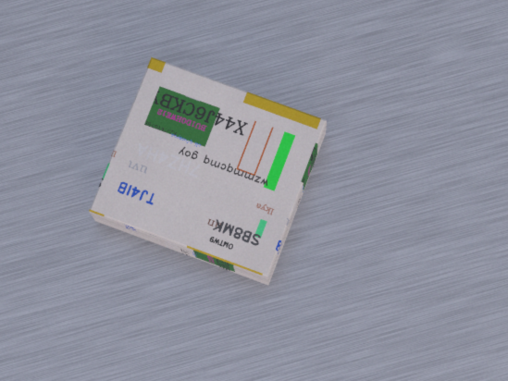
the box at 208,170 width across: 8.5cm
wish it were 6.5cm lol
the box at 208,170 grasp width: 8.5cm
